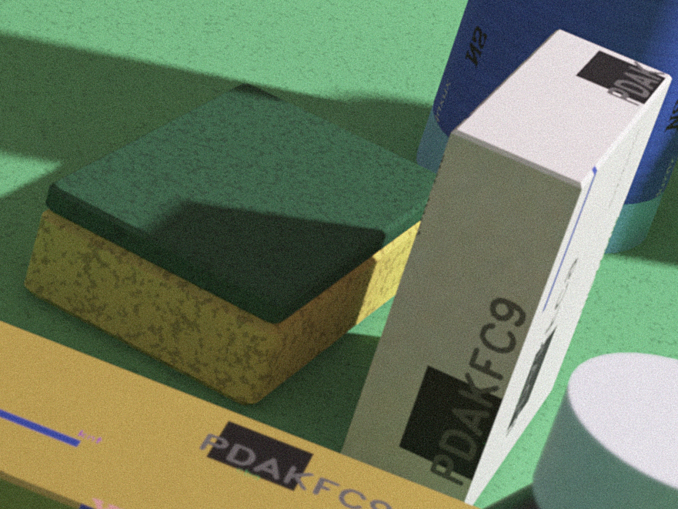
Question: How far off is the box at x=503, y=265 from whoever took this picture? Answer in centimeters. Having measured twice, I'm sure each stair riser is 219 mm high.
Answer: 45.6 cm

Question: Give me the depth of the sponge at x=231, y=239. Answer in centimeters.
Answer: 50.6 cm

